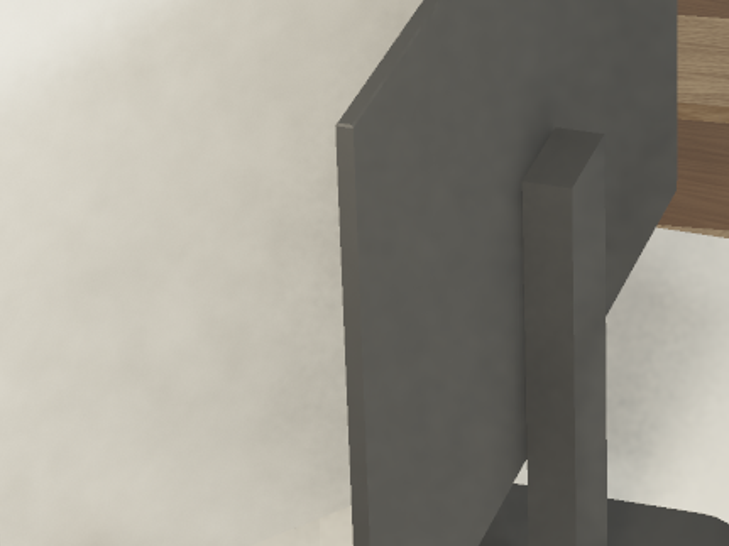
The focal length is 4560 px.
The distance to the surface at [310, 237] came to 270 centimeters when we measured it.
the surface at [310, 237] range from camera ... 270 centimeters
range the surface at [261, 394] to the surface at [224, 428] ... 3 centimeters
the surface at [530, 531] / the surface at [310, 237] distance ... 23 centimeters
